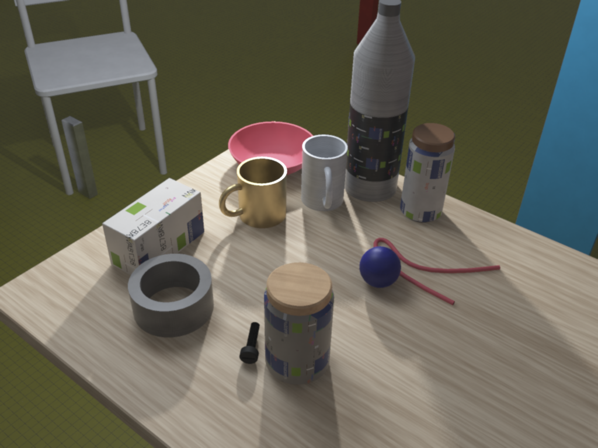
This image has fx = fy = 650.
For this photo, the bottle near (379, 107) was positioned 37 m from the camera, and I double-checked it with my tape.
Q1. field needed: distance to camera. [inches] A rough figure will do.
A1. Roughly 37 inches. The 37 m figure must have the wrong number or unit.

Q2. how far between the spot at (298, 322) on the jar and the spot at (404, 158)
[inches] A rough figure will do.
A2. 88 inches

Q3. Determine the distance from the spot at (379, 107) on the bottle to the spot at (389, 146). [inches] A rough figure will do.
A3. 3 inches

